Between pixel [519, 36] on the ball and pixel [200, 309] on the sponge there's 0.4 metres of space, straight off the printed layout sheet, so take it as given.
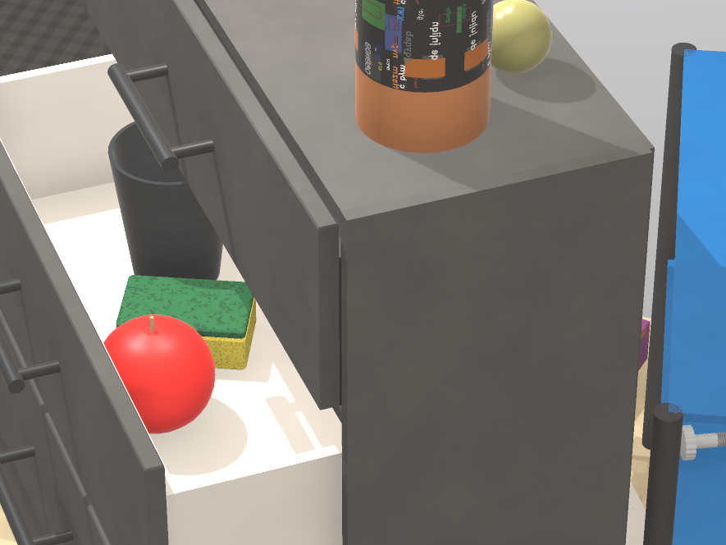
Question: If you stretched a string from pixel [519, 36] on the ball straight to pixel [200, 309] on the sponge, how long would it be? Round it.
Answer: 0.4 metres

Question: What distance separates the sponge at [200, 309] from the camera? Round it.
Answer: 2.1 metres

